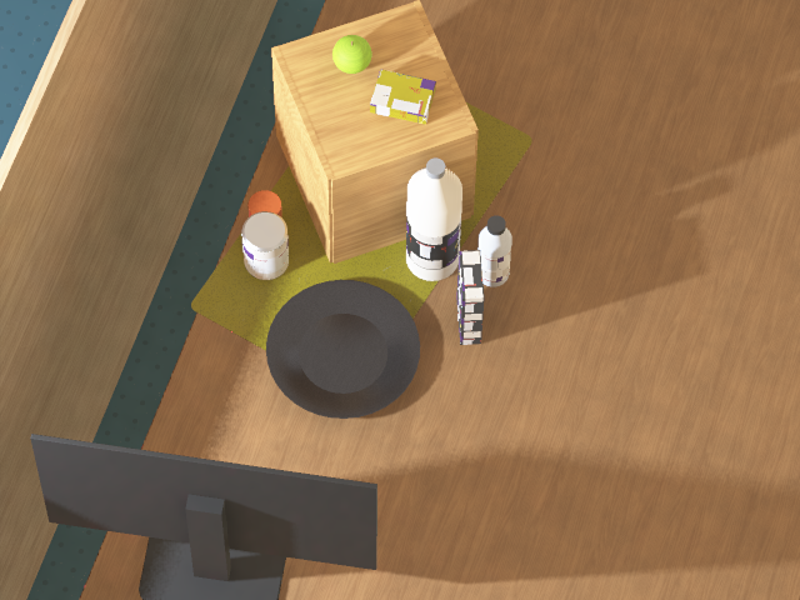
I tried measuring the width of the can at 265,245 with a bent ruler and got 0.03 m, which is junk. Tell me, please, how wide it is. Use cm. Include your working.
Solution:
Distance from the camera ≈ 546.1 cm
Edges: (243, 245), (288, 245)
Apparent size = 288 - 243 = 45 px
Focal length ≈ 3370 px
Real size = distance from the camera · apparent size / focal length = 546.1 · 45 / 3370 = 7.3 cm
